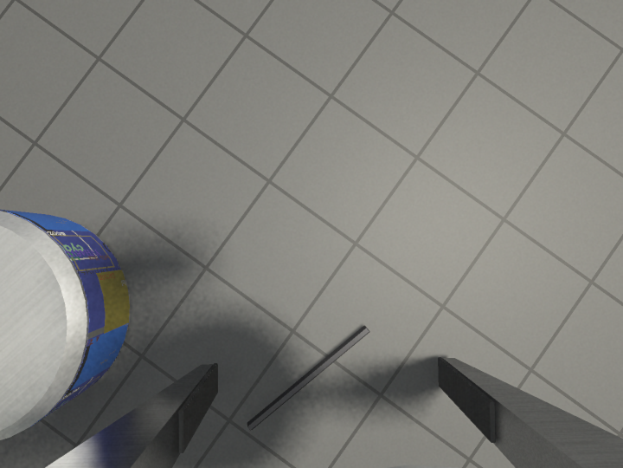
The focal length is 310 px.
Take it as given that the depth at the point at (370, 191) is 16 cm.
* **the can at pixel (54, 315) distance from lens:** 11.9 cm
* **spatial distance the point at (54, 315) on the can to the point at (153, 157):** 8.4 cm
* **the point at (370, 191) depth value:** 16 cm
